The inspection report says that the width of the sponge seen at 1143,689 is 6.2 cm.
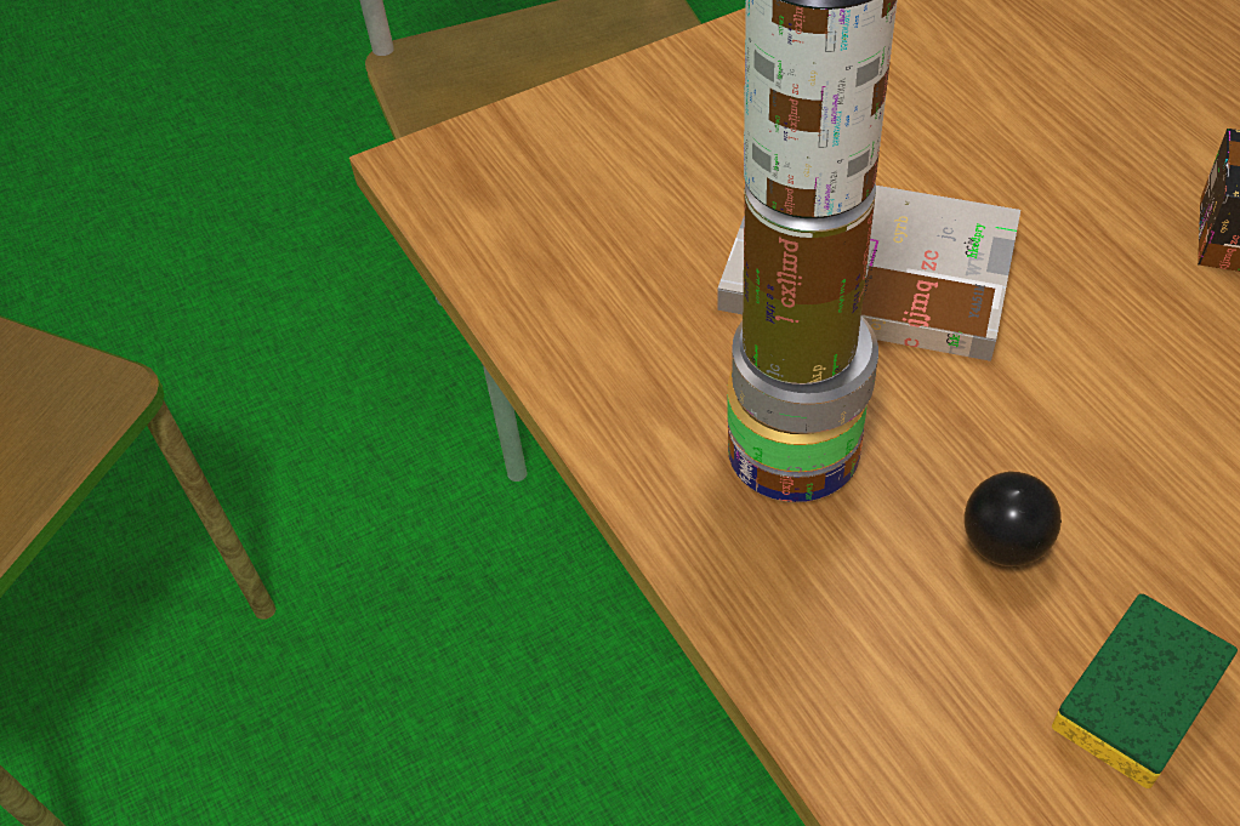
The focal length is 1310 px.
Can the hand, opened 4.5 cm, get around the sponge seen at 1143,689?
No

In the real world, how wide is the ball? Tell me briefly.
5.5 cm wide.

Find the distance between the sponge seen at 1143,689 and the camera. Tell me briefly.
The camera is 72.1 cm from the sponge seen at 1143,689.

